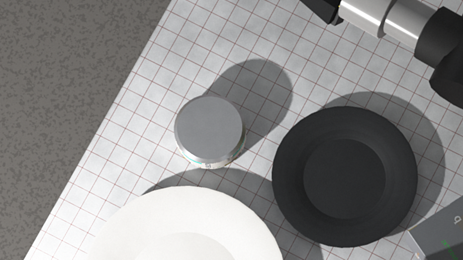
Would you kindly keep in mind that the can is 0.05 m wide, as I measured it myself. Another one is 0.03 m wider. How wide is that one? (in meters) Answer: 0.08 m
